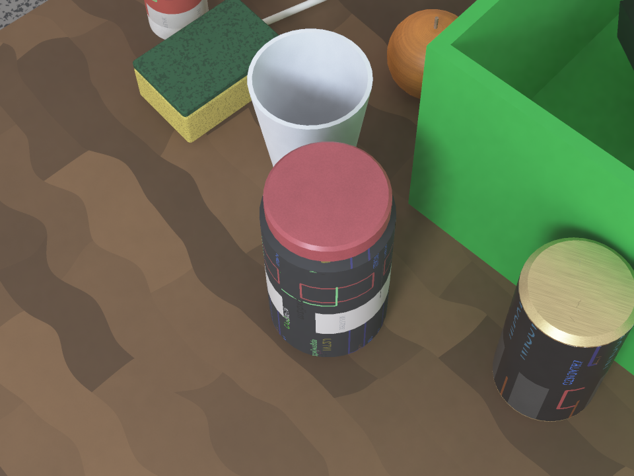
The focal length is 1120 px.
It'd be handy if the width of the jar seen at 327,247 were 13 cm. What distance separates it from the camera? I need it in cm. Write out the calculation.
True span ~ 7.3 cm
Edges: (263, 249), (392, 249)
Span in the image = 392 - 263 = 129 px
Depth = focal length * true span / span in the image = 1120 * 7.3 / 129 = 63.4 cm
